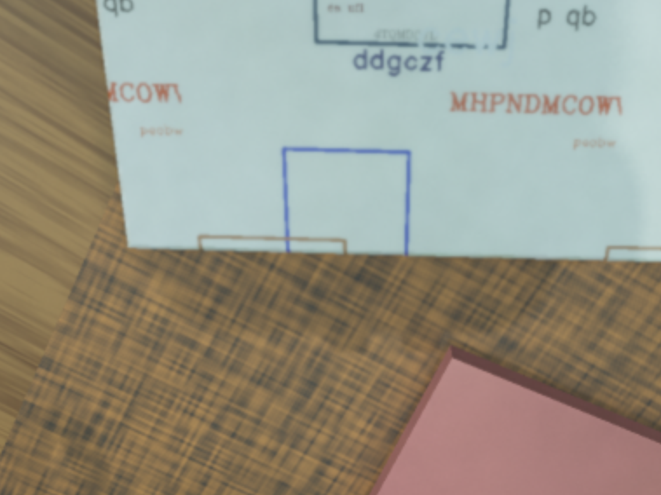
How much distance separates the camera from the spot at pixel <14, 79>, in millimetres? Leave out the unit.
156
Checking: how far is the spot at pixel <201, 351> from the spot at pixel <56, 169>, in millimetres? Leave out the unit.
57
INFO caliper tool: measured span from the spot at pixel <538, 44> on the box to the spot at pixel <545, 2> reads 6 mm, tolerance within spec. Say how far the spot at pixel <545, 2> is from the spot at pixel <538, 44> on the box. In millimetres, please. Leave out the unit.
6
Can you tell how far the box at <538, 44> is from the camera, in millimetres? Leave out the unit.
95
